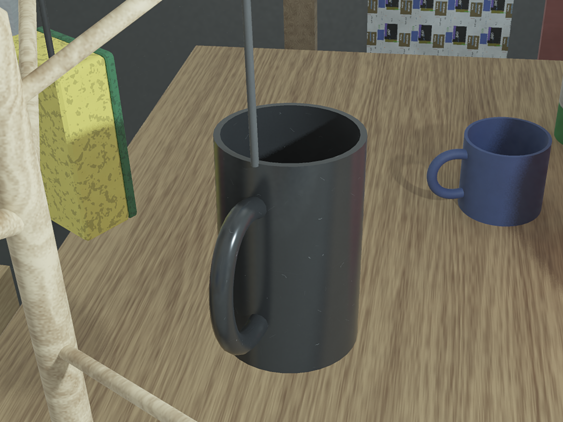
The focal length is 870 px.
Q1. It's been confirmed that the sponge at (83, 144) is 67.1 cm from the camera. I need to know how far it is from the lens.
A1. 67.1 cm

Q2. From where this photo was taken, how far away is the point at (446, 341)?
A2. 92 cm

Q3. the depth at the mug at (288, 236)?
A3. 49 cm

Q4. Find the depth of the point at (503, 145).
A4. 115 cm

